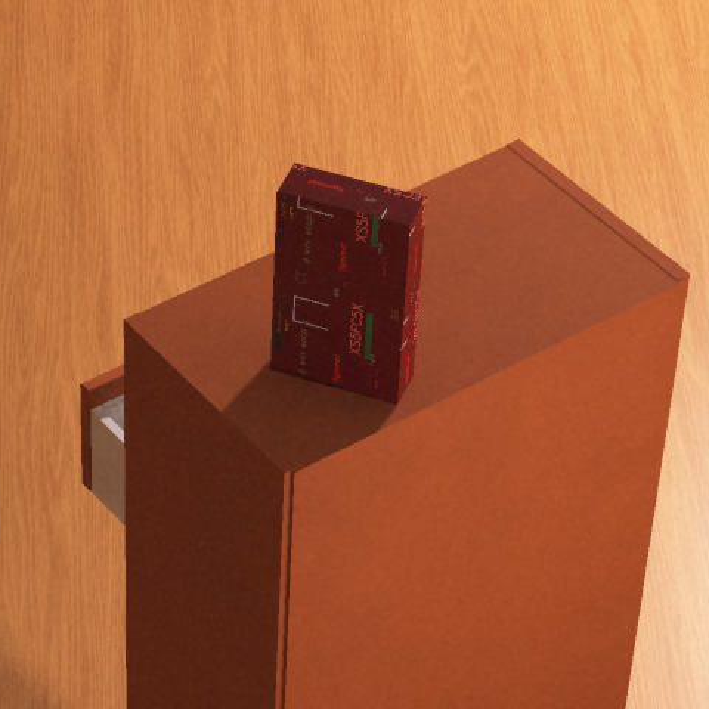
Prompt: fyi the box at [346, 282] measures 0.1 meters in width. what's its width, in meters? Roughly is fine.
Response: 0.1 meters

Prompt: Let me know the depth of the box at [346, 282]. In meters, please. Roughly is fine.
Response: That's 2.2 meters.

